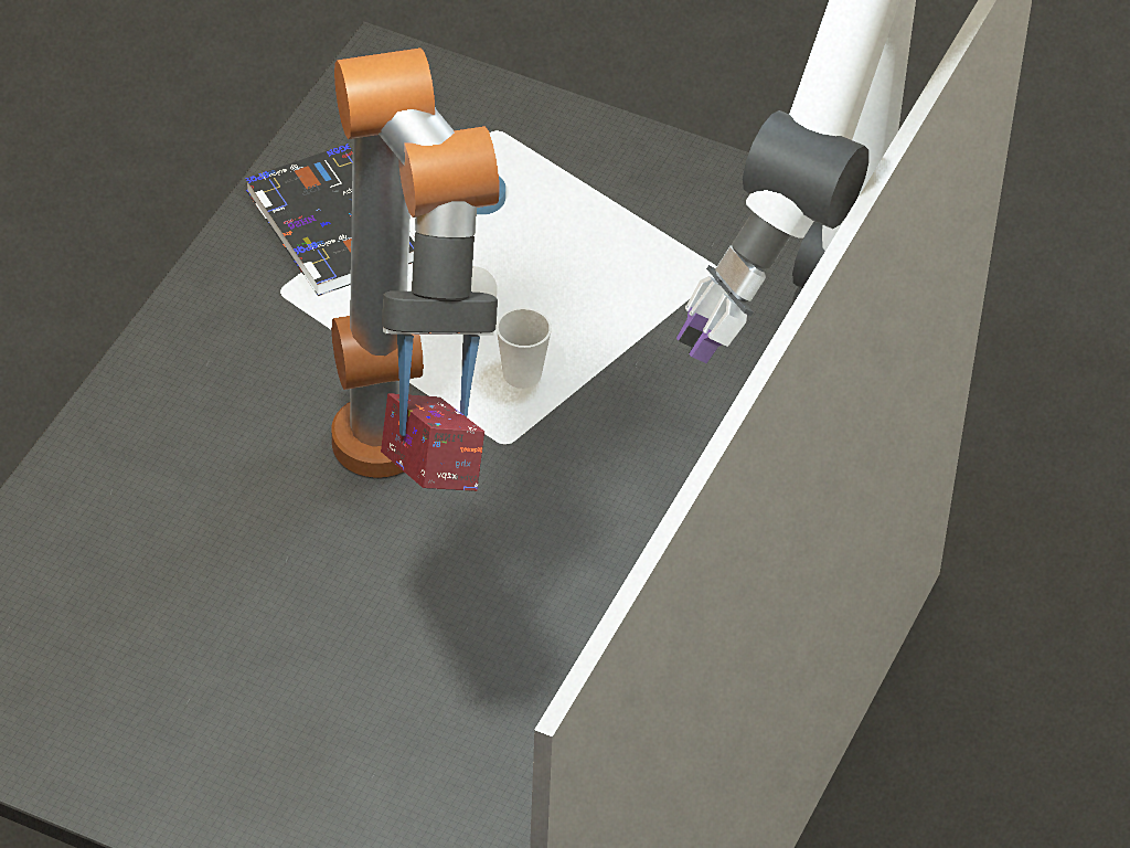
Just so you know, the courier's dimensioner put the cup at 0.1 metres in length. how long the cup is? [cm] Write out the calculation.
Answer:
Real size = 10.0 cm, as given
No estimate is needed, so the answer is 10.0 cm.
